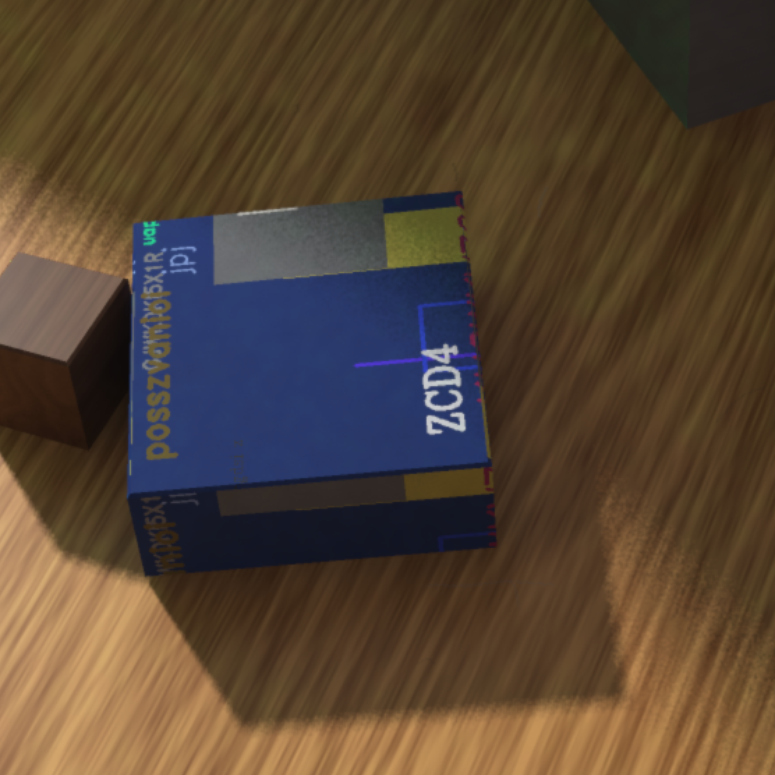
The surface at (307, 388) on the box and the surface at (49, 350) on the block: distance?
The surface at (307, 388) on the box and the surface at (49, 350) on the block are 60 millimeters apart.
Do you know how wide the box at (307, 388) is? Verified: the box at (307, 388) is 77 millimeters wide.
Edge to edge, the box at (307, 388) spans 77 millimeters.
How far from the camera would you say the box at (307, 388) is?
The camera sees the box at (307, 388) at a depth of 536 millimeters.
